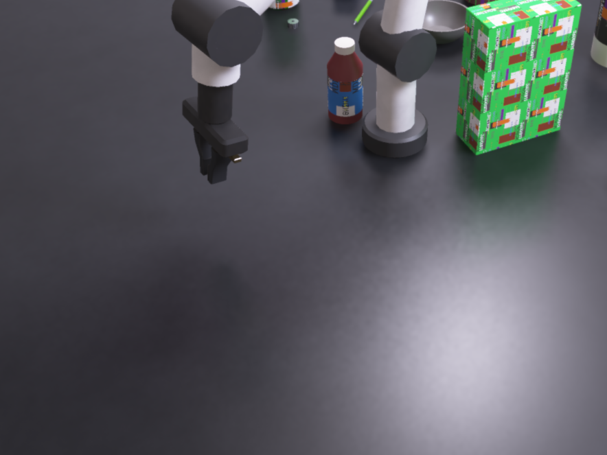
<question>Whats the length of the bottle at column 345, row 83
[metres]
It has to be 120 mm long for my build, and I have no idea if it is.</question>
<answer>The longest visible dimension of the bottle at column 345, row 83 is 0.14 m.</answer>
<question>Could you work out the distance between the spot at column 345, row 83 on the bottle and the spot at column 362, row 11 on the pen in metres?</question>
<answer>The spot at column 345, row 83 on the bottle and the spot at column 362, row 11 on the pen are 0.36 m apart.</answer>
